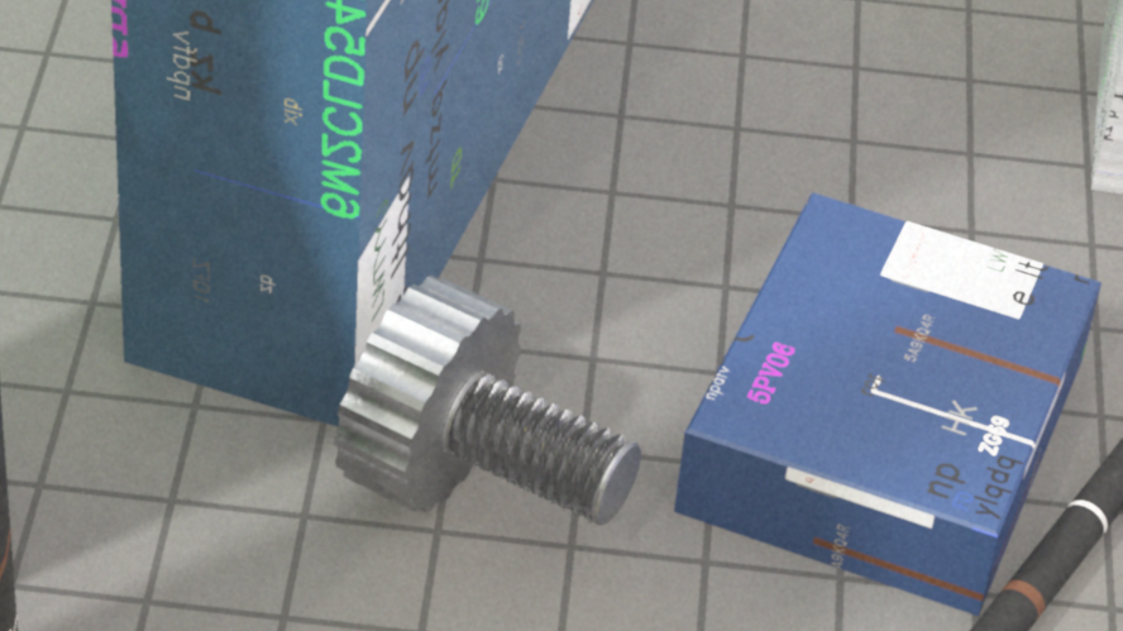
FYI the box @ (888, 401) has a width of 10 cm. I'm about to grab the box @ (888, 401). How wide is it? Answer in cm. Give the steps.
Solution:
Actual size = 10.0 cm (given)
So the width is 10.0 cm.
